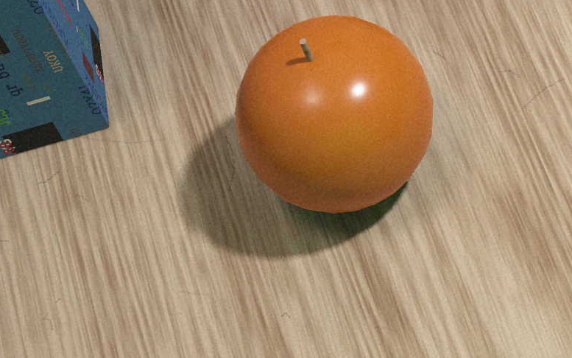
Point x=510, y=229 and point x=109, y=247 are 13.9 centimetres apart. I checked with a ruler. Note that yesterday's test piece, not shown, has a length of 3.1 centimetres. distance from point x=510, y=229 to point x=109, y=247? 13.9 centimetres
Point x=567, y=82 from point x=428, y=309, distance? 9.5 centimetres
